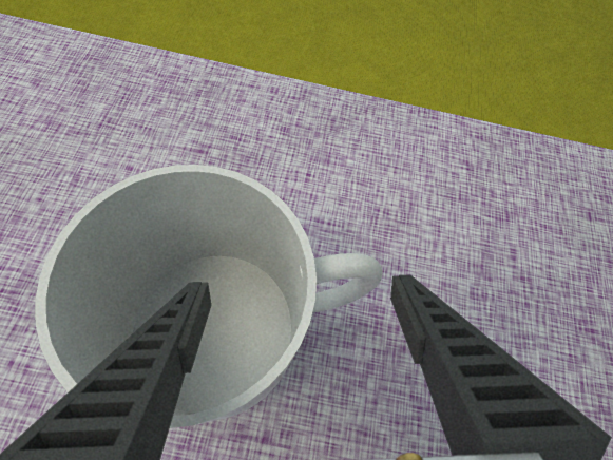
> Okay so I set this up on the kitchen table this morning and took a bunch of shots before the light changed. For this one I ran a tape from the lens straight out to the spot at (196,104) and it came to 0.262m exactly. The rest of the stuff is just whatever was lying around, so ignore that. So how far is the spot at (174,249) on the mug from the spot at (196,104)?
0.117m
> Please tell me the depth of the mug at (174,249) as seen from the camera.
0.192m
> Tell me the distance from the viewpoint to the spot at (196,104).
0.262m
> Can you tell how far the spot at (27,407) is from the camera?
0.181m
